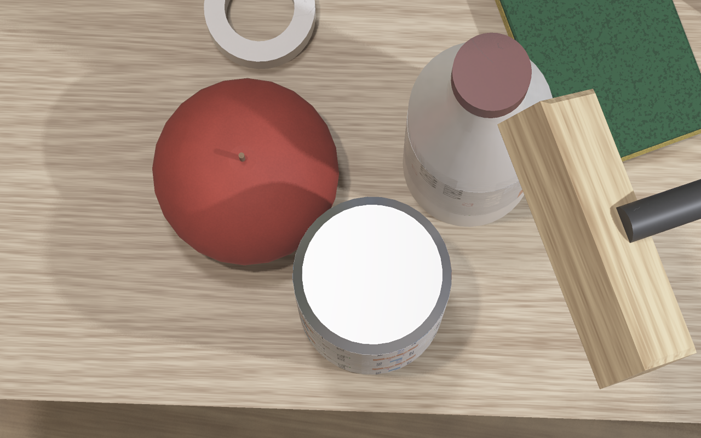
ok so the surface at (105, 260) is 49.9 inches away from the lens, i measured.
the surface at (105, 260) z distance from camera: 49.9 inches
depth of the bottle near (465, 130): 43.1 inches
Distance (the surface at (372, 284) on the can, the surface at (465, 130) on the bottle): 3.4 inches
